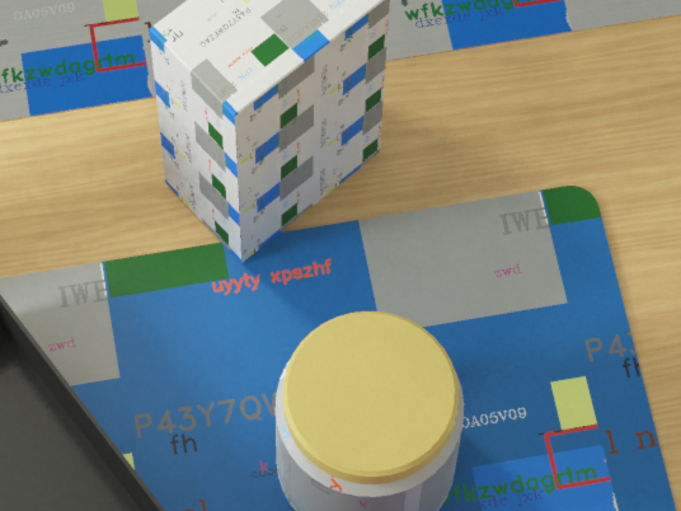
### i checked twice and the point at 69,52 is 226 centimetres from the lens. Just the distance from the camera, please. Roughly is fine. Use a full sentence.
In camera coordinates, the point at 69,52 has a depth of 226 centimetres.

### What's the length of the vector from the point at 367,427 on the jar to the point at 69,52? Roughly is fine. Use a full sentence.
A straight line from the point at 367,427 on the jar to the point at 69,52 would be 114 centimetres long.

